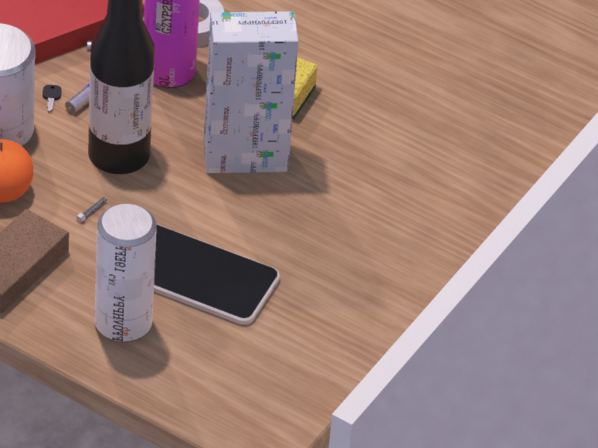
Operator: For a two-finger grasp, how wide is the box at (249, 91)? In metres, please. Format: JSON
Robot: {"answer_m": 0.08}
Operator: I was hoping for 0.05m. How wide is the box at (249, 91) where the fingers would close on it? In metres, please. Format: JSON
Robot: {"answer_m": 0.08}
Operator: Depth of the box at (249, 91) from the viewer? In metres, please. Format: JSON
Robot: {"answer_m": 3.52}
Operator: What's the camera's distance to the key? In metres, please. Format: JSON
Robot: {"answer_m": 3.66}
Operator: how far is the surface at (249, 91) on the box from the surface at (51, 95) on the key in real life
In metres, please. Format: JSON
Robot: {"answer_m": 0.24}
